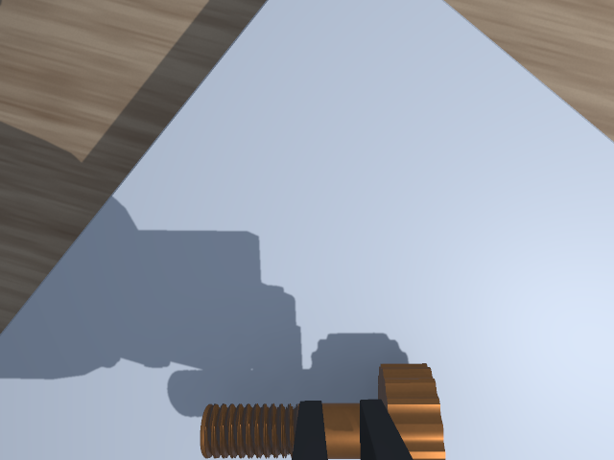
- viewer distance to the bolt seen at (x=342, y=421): 5.5 inches.
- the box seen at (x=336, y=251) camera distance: 6.4 inches.
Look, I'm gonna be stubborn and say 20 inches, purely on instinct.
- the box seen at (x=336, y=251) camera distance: 6.4 inches.
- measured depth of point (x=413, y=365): 5.8 inches.
